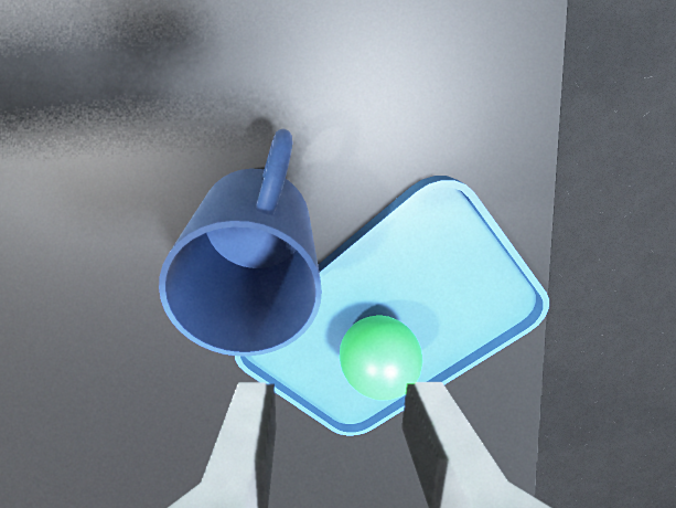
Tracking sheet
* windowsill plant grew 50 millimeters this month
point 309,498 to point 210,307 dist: 363 millimeters
